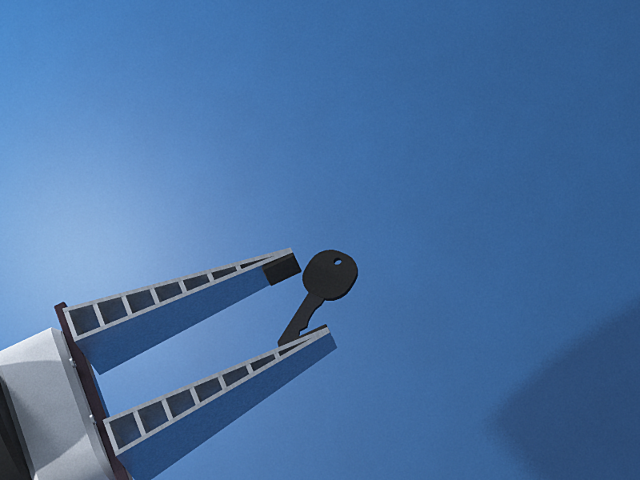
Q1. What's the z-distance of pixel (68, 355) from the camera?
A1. Around 85.8 cm.

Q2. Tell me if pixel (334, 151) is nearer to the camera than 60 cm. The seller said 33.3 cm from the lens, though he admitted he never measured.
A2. No.

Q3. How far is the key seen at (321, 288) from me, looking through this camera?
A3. Around 85.8 cm.

